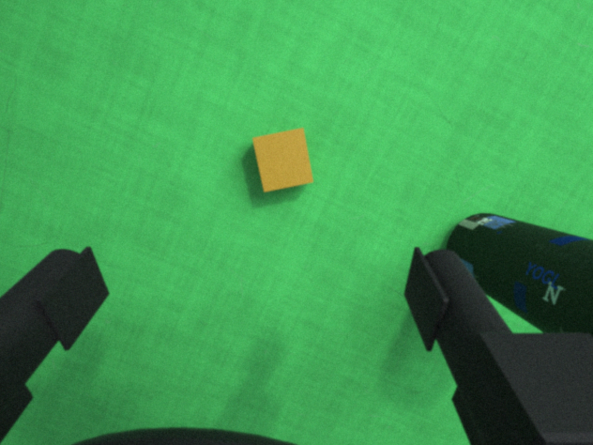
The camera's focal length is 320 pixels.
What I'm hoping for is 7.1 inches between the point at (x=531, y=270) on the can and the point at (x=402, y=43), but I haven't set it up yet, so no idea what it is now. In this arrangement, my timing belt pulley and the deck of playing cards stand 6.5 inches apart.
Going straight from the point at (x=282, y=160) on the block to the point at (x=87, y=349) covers 8.2 inches.
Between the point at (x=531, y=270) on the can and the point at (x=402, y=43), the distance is 6.3 inches.
